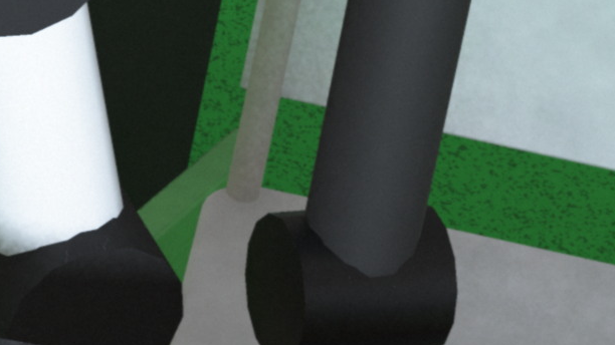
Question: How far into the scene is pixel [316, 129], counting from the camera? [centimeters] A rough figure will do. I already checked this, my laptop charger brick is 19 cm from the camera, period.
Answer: The camera is separated from pixel [316, 129] by 502 cm.

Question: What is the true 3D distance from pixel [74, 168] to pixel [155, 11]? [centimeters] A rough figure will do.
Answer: From pixel [74, 168] to pixel [155, 11] it is 170 cm.

